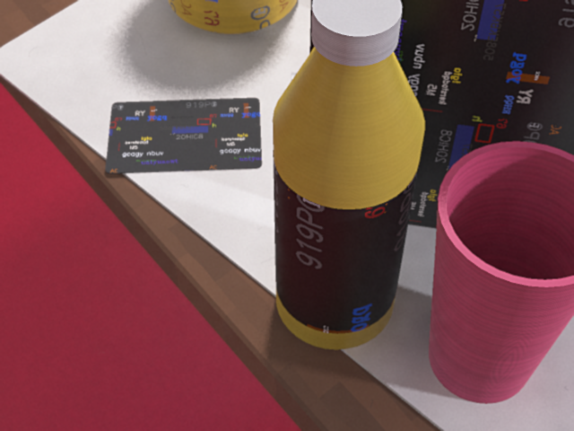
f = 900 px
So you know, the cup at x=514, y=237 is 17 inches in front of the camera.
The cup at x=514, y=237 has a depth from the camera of 17 inches.
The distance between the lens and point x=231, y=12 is 23 inches.
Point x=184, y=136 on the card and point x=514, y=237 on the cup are 9 inches apart.
